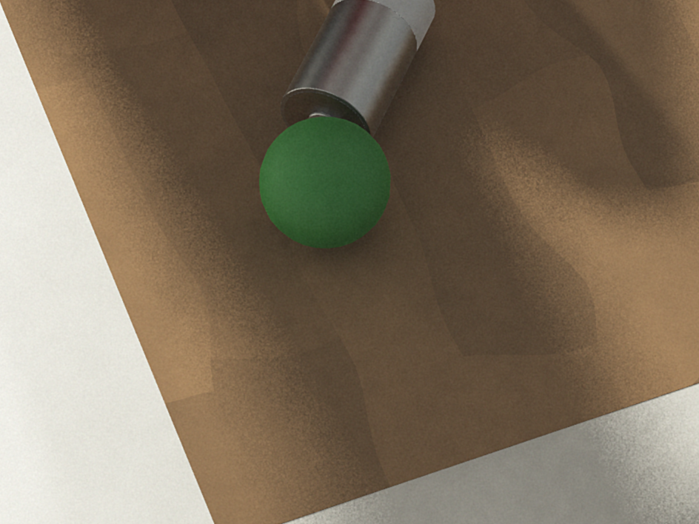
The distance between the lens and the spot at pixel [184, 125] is 82 centimeters.
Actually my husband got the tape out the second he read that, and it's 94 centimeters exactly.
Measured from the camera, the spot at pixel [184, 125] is 94 centimeters away.
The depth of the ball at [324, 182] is 87 centimeters.
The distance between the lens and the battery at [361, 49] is 91 centimeters.
